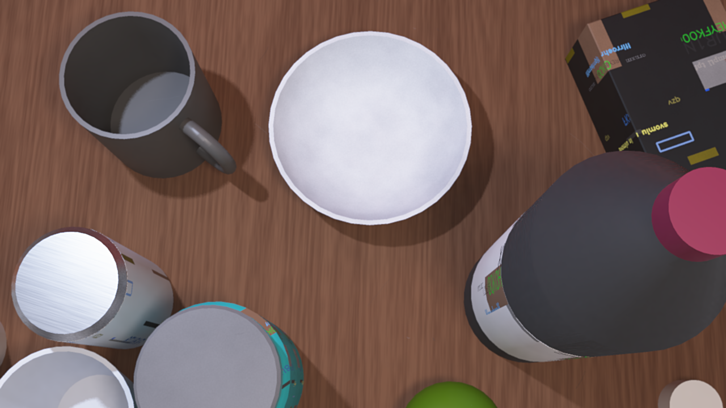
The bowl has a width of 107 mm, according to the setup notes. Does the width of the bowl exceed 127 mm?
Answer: no
